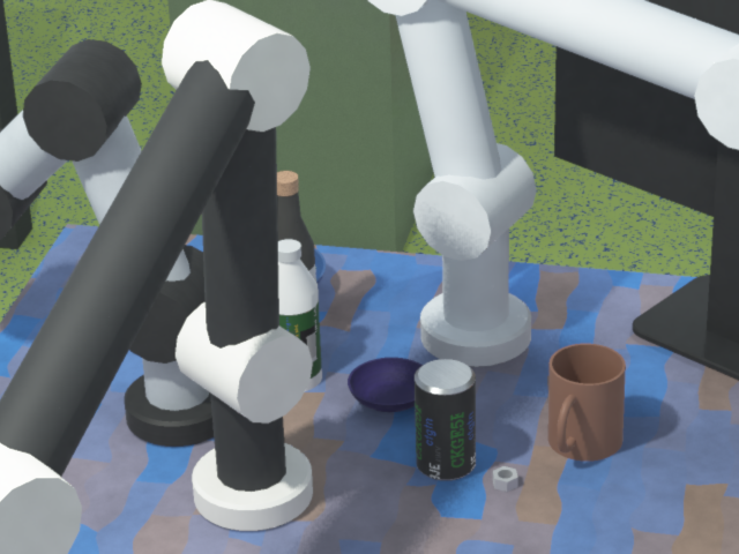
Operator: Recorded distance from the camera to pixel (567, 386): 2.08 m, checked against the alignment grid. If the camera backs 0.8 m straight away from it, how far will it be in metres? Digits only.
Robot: 2.88
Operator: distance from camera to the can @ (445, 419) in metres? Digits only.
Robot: 2.05
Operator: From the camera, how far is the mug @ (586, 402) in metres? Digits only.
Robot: 2.08
